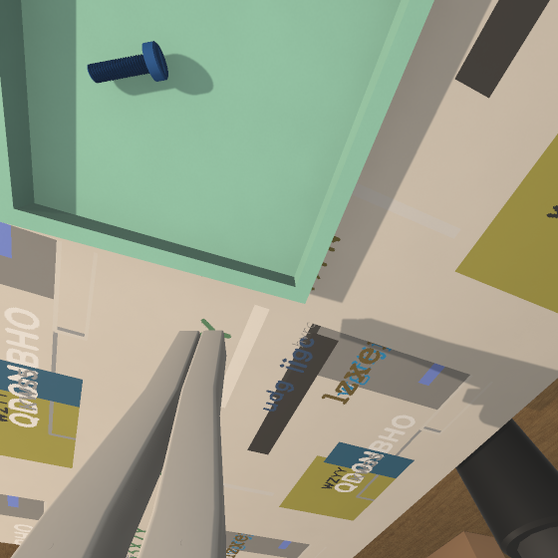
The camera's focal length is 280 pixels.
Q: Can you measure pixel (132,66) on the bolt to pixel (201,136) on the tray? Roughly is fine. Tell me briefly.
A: Around 0.03 m, point to point.
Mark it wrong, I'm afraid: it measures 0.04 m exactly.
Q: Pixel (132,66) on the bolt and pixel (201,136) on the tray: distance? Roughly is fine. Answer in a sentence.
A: I'll go with the given 0.04 m.
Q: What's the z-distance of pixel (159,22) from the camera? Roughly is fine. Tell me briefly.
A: 0.13 m from the camera.
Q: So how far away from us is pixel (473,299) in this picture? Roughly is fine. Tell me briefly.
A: 0.2 m from the camera.
